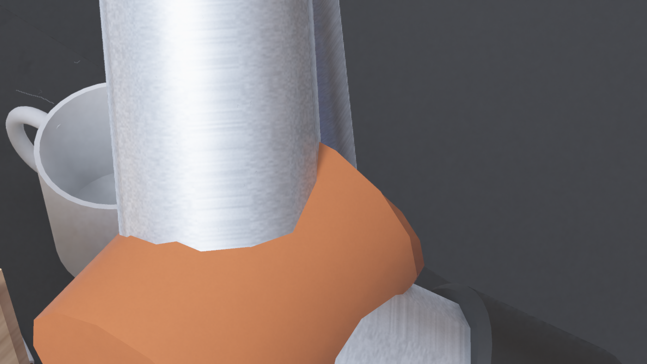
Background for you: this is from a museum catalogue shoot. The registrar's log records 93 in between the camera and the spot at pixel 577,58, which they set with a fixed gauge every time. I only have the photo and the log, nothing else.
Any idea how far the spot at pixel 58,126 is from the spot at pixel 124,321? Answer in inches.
About 21.1 in.
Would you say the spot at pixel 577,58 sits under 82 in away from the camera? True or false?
False.
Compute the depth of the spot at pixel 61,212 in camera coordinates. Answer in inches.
About 37.7 in.
